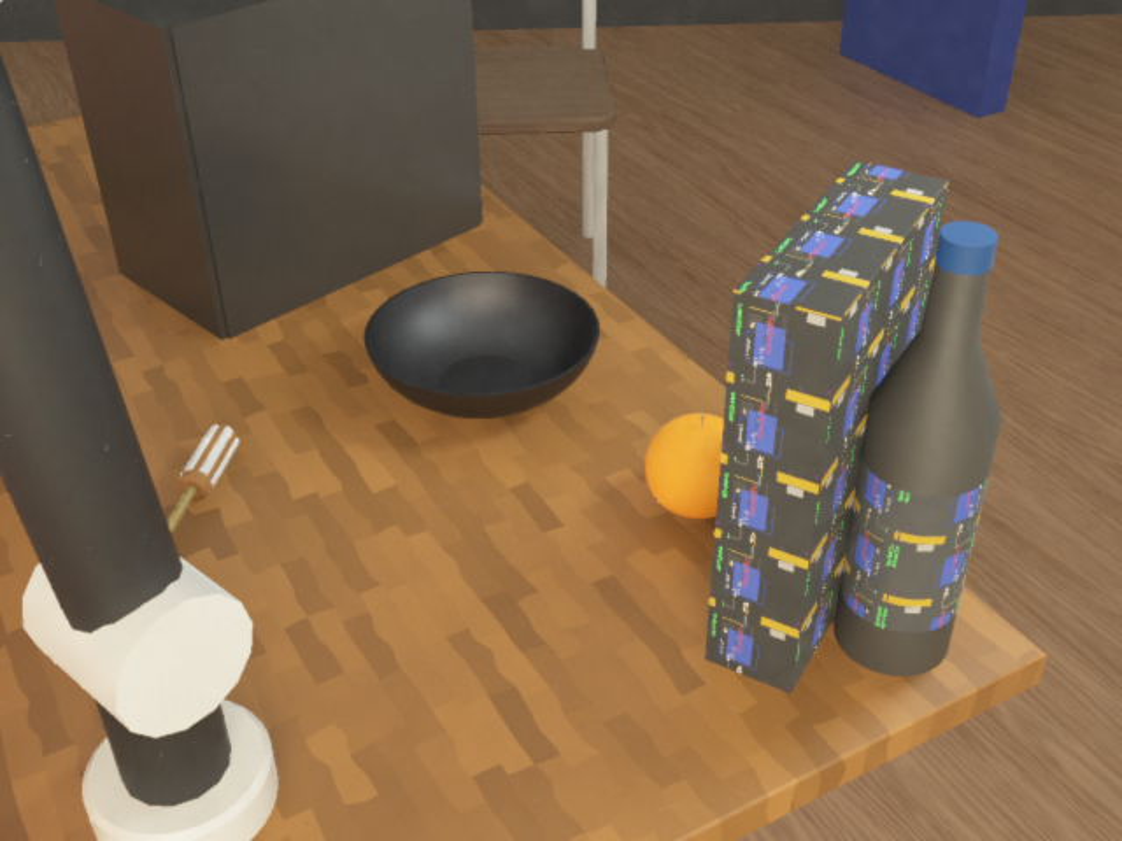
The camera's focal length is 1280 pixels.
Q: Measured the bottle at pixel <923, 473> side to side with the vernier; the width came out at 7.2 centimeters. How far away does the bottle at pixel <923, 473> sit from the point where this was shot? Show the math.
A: Real size ≈ 7.2 cm, as given
Edge pixels: (865, 435), (991, 460)
Size in the image = sqrt((991 - 865)^2 + (460 - 435)^2) = 128 px
Depth = focal length * real size / size in the image = 1280 * 7.2 / 128 = 72.0 cm
